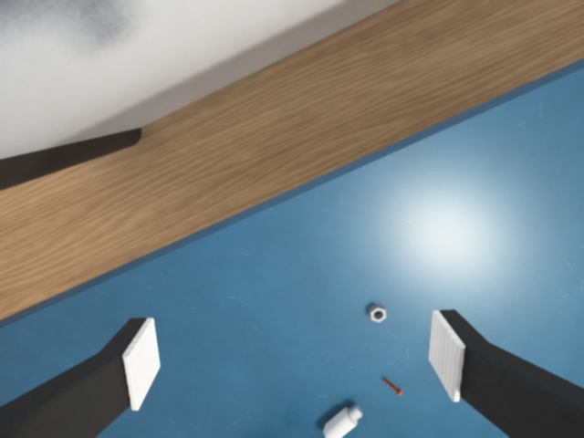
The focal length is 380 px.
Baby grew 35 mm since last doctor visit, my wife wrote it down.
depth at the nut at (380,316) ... 417 mm
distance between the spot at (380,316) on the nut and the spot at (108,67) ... 357 mm
